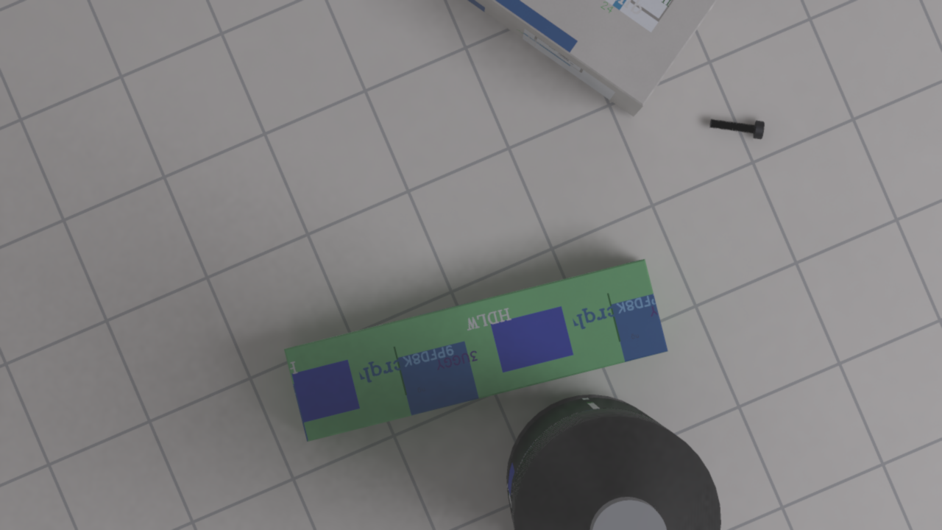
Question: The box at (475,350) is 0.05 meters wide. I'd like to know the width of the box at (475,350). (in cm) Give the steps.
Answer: True span ≈ 5.0 cm (given)
There's nothing to calculate: the width is 5.0 cm.
